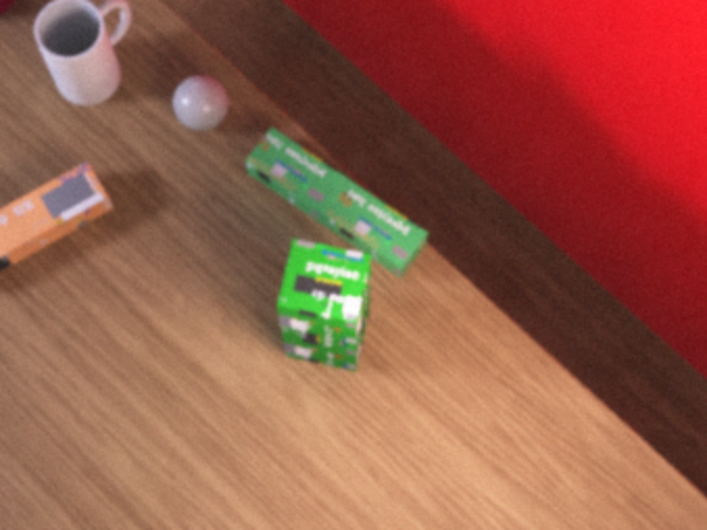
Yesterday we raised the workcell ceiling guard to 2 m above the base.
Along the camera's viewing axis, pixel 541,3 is 1.7 m out.
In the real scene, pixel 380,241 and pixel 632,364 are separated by 0.8 m, point to point.
